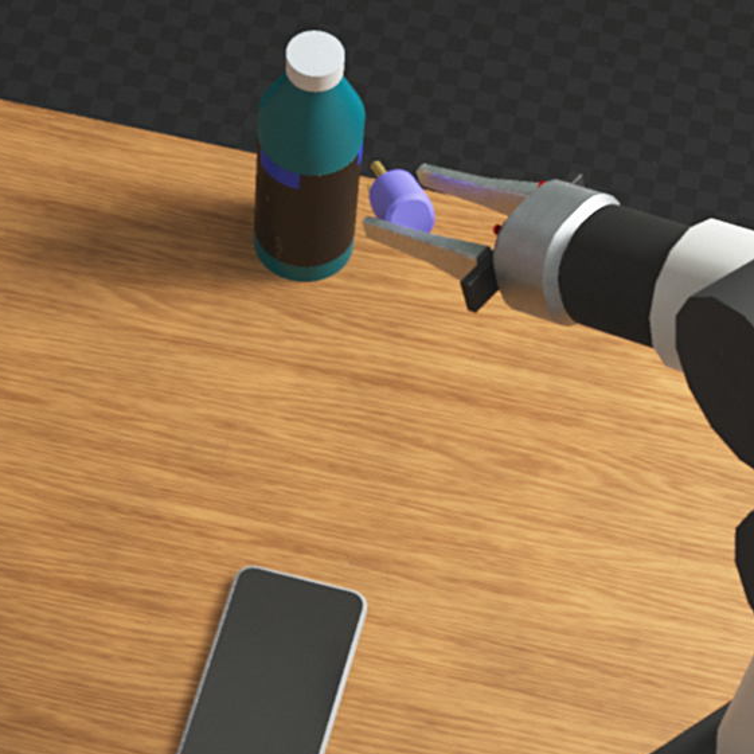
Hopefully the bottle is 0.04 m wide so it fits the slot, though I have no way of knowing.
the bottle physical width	0.06 m
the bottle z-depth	1.67 m
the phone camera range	1.61 m
